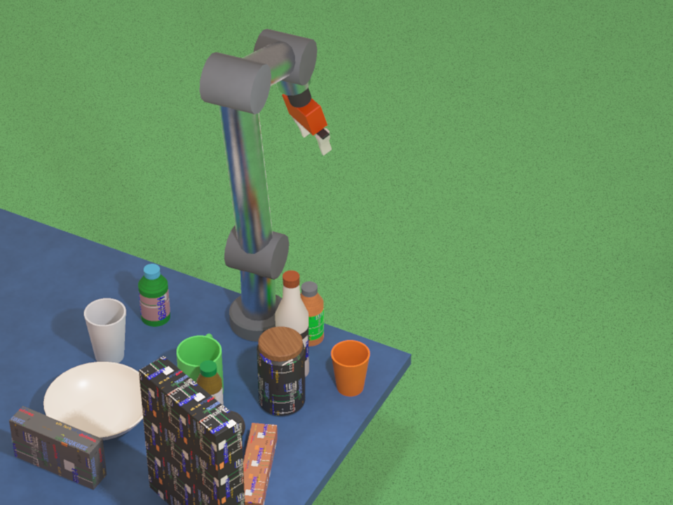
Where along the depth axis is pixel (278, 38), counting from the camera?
3.27m.

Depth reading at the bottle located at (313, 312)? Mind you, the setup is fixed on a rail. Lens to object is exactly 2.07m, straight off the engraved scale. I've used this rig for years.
2.07m.

